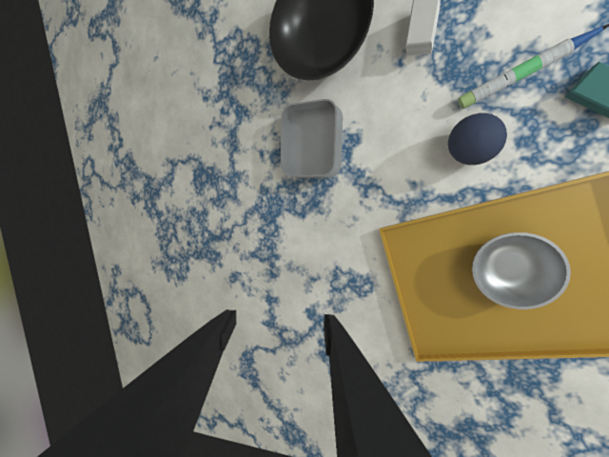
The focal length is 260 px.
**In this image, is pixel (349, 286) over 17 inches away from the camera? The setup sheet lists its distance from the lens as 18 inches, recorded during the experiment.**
Yes

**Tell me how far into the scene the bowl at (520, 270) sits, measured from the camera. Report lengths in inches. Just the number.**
13.6

